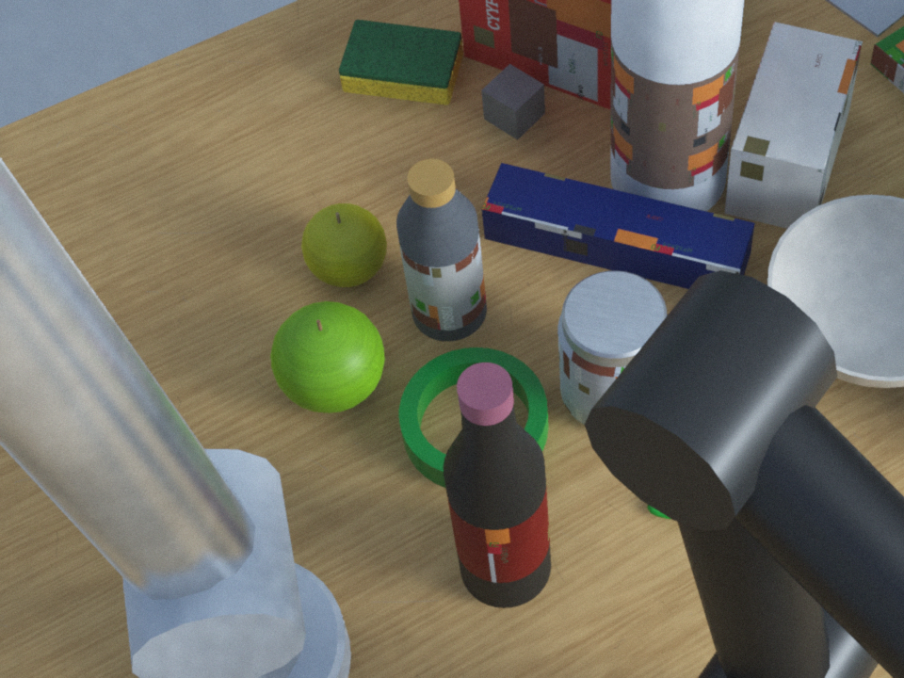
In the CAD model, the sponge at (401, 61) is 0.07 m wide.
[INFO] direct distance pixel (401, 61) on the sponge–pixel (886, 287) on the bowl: 0.48 m
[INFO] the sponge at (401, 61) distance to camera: 1.5 m
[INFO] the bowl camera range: 1.4 m
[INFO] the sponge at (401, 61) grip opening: 0.07 m
